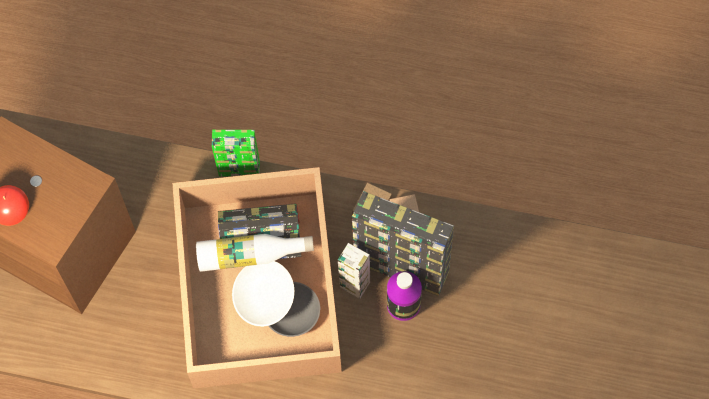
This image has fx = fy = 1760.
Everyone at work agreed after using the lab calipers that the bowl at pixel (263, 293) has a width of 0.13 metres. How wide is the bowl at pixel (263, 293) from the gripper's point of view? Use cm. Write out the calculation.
Real size = 13.0 cm (from the question)
There's nothing to calculate: the width is 13.0 cm.
